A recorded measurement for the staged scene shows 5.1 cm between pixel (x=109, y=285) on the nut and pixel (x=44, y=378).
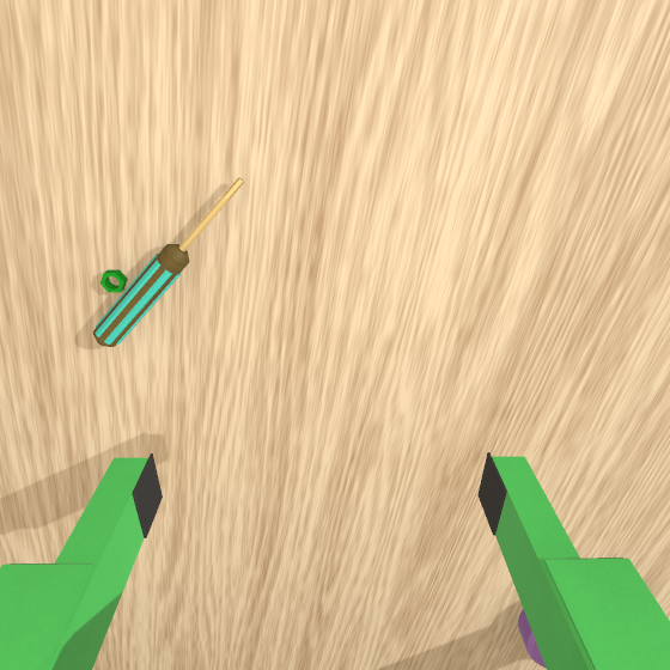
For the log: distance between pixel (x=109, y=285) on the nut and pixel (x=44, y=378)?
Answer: 5.1 cm
